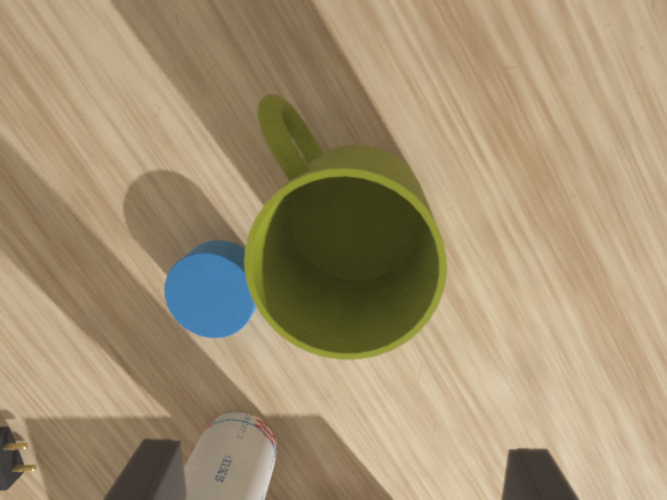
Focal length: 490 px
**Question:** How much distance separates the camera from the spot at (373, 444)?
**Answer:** 33.3 centimetres

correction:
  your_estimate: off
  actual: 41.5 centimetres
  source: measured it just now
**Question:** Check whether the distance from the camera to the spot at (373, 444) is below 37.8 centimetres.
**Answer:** no

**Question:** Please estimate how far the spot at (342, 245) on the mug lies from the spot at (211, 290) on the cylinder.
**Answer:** 10 centimetres

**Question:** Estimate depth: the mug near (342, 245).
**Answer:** 35.9 centimetres

